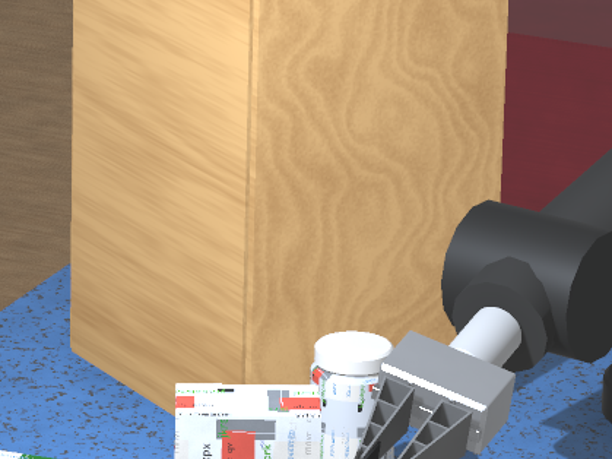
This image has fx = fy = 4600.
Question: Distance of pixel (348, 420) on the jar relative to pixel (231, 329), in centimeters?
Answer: 16 cm

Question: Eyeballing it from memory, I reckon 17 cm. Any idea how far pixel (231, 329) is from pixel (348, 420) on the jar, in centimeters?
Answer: 16 cm

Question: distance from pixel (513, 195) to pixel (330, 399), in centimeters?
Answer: 130 cm

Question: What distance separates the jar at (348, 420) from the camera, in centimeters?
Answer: 345 cm

